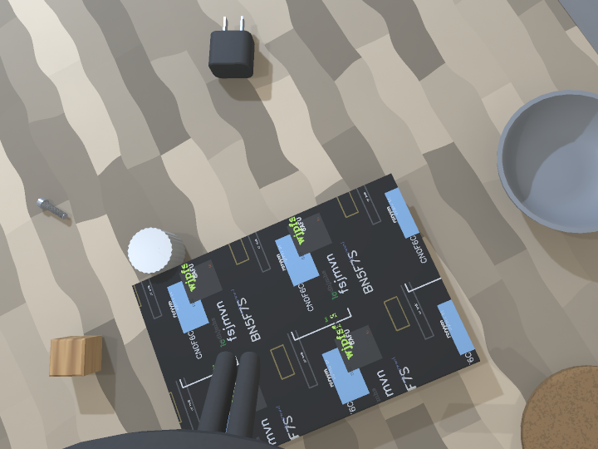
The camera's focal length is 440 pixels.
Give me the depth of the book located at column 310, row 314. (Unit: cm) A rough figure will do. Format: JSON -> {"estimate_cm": 28}
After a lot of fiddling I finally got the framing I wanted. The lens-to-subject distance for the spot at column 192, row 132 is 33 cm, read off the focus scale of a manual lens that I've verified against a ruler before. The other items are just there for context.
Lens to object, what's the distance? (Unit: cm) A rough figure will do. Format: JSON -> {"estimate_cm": 33}
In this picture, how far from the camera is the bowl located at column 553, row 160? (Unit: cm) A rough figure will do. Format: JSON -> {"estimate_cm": 30}
